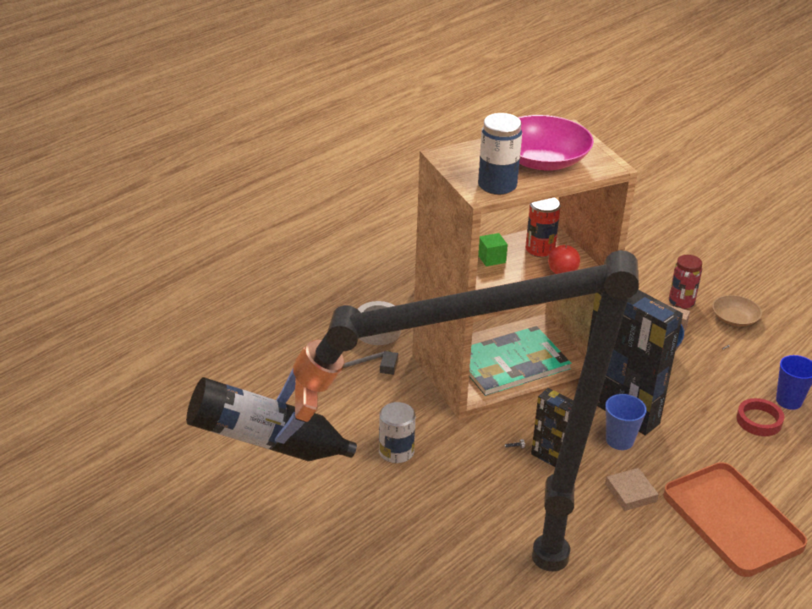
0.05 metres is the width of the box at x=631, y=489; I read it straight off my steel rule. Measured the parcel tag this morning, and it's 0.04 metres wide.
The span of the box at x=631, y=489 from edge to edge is 0.05 metres.
